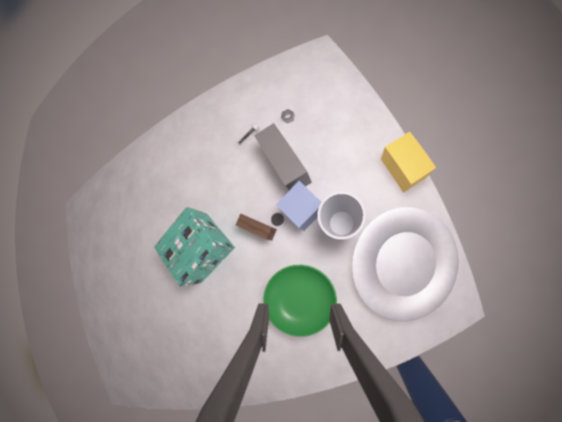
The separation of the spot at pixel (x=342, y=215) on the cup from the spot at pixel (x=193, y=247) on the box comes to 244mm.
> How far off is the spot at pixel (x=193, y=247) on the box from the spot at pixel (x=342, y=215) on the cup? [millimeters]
244
